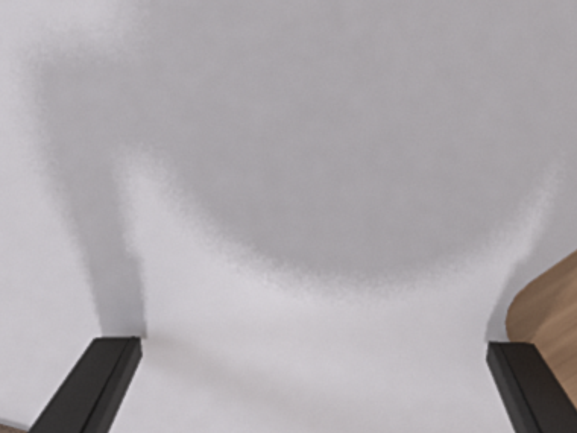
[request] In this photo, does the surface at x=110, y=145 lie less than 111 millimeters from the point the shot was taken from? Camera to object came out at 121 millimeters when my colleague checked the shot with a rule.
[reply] No.
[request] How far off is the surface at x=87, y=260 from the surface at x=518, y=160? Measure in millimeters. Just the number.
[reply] 88
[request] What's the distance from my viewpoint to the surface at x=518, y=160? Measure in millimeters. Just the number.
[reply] 118
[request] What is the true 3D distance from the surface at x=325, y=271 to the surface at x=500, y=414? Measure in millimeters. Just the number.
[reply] 55
